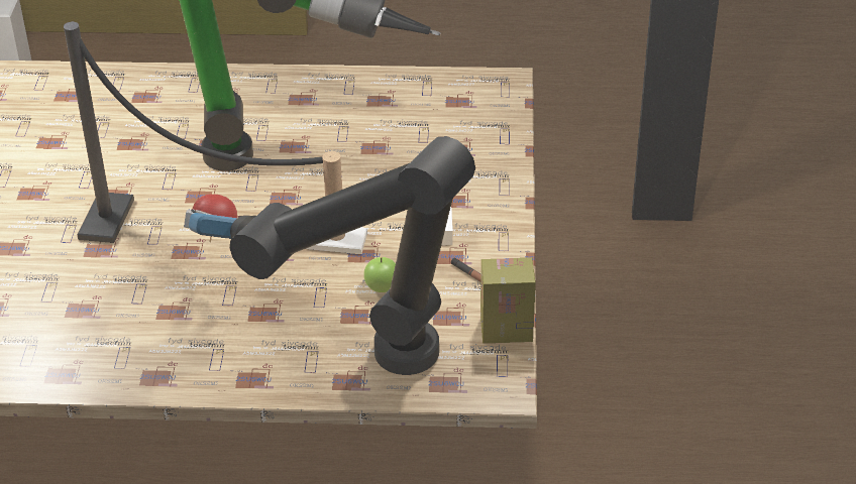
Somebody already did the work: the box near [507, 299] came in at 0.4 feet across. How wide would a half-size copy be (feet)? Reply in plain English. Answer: That would be 0.2 feet.
